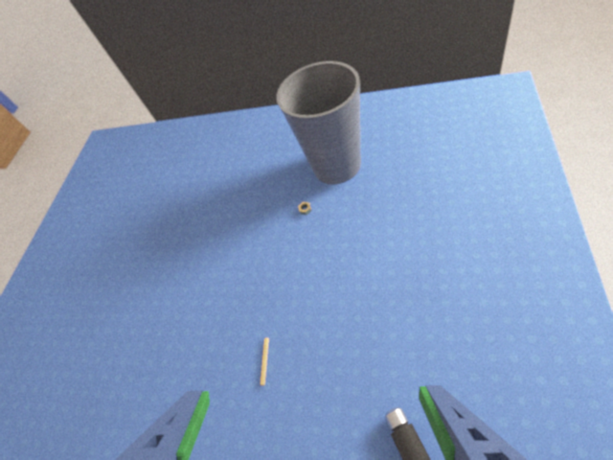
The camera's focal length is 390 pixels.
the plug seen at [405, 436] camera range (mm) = 275
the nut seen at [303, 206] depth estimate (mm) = 432
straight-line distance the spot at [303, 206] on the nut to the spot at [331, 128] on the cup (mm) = 102
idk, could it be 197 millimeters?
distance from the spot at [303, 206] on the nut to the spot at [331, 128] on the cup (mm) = 102
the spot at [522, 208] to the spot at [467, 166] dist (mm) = 72
